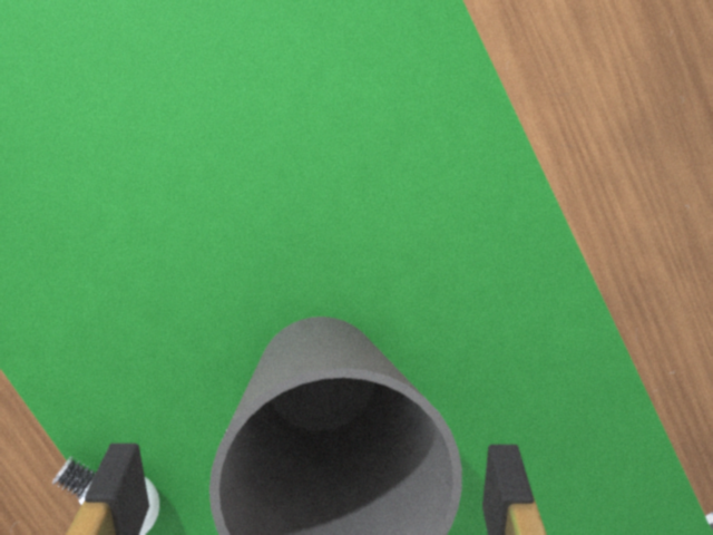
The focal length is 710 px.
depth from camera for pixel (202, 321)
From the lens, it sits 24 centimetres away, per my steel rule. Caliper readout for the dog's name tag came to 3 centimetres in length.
24 centimetres

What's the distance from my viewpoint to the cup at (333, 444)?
24 centimetres

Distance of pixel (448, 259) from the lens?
24.5 centimetres

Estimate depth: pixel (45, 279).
23.2 centimetres

